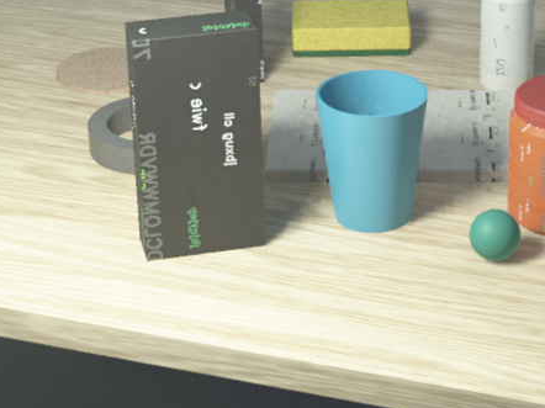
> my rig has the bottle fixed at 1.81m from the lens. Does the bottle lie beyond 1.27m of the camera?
Yes
